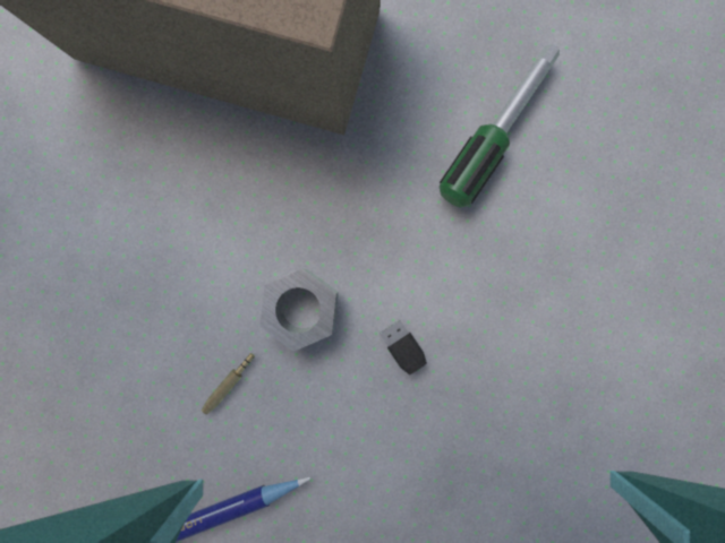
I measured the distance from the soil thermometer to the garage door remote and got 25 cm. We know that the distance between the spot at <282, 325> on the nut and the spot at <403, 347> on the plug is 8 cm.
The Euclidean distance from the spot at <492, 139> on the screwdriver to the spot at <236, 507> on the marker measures 29 cm.
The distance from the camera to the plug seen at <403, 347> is 28 cm.
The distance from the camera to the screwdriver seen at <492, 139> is 27 cm.
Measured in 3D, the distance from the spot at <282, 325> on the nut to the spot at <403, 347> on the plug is 8 cm.
